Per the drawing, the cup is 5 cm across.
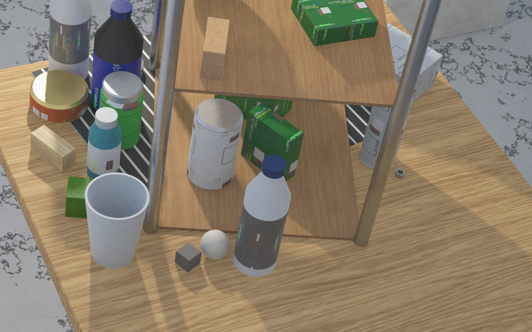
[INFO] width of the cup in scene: 5 cm
